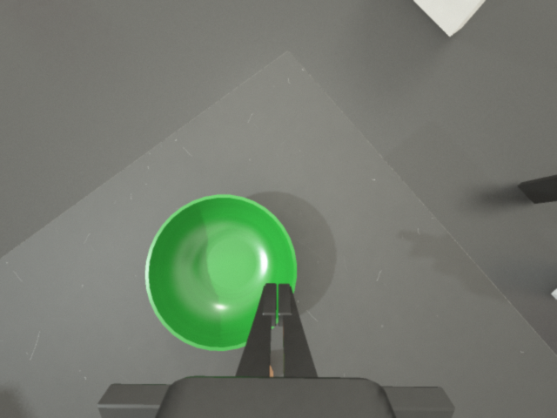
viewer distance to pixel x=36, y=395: 241mm
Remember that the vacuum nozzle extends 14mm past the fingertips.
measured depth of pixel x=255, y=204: 213mm
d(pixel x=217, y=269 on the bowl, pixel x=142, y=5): 1736mm
